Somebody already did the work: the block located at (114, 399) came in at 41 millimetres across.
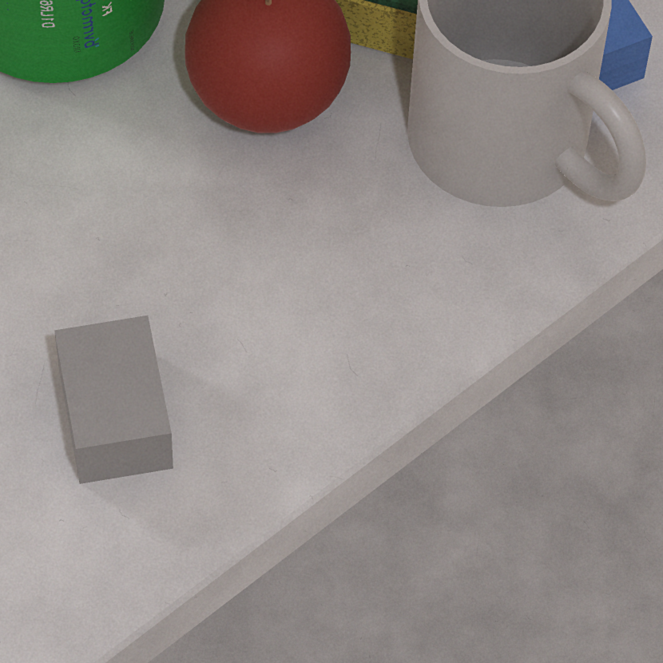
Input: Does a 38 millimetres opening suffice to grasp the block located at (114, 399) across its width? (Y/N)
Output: N.
